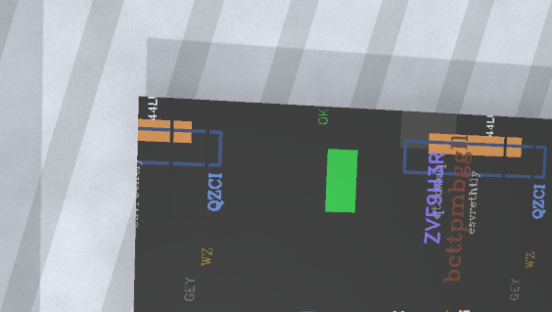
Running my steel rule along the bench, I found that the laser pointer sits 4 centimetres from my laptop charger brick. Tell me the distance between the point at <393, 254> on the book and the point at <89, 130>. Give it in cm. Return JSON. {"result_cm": 11}
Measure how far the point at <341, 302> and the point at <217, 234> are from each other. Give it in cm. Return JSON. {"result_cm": 5}
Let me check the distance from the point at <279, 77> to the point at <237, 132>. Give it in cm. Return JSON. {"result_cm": 3}
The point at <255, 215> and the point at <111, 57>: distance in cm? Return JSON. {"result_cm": 7}
